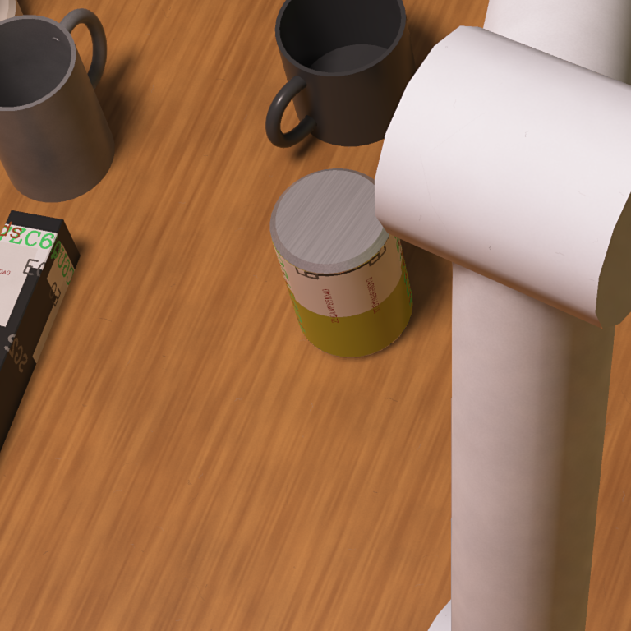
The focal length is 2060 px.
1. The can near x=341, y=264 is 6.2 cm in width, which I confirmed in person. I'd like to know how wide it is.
6.2 cm
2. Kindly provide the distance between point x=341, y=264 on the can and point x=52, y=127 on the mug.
20.6 cm
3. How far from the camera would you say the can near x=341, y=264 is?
103 cm
